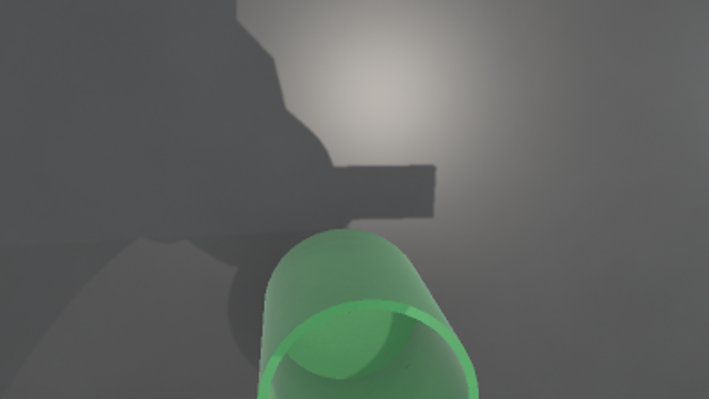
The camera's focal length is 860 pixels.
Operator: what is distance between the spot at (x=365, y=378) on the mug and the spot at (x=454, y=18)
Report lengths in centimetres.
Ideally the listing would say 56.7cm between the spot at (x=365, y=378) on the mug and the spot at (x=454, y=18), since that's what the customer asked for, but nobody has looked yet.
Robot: ~15.3cm
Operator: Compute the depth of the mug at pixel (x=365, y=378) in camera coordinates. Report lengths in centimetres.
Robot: ~35.9cm
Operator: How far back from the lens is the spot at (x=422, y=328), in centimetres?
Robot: ~34.6cm
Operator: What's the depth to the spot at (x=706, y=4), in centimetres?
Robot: ~35.2cm
